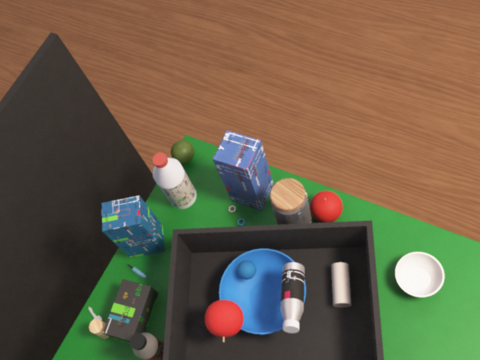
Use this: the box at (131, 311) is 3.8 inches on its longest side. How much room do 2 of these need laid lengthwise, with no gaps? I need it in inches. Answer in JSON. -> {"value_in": 7.6}
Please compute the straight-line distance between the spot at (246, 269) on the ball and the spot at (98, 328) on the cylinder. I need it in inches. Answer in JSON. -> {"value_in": 10.5}
